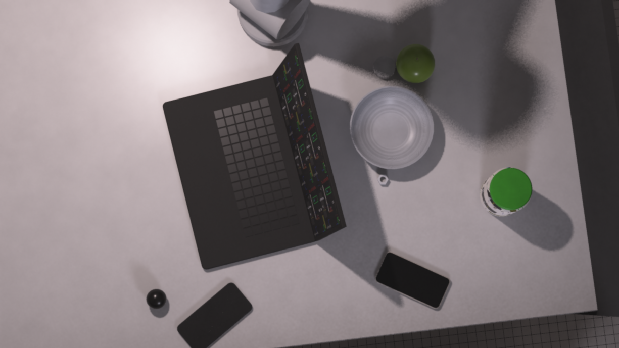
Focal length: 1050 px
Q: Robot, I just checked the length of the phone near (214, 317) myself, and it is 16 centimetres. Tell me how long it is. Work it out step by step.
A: Actual size ≈ 16.0 cm, as given
So the length is 16.0 cm.
